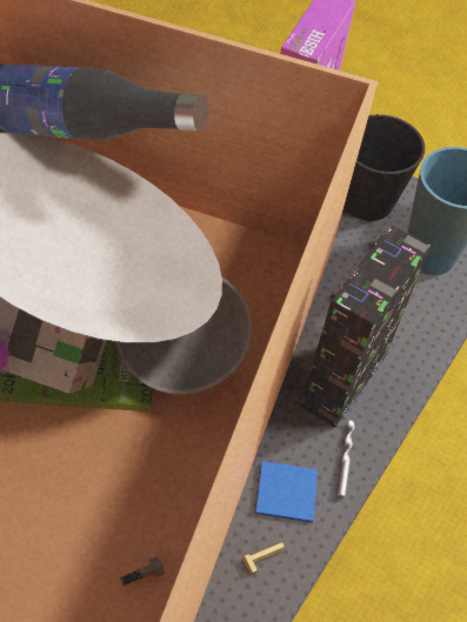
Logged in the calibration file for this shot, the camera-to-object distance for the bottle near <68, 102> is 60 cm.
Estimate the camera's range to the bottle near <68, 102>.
60 cm
